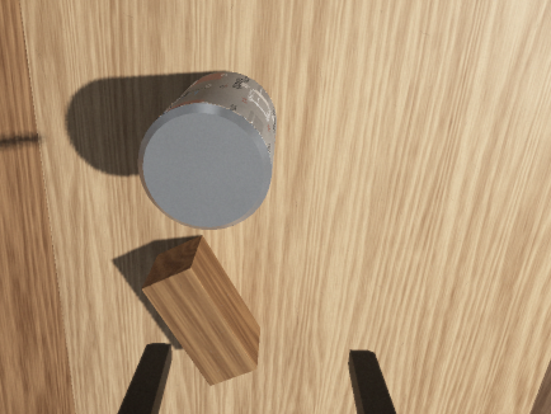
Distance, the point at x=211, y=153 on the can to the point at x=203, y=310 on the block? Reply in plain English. 16 centimeters or so.
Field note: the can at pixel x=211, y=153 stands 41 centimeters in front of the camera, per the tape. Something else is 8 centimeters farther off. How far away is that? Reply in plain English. Going by the figure you gave, it's 49 centimeters.
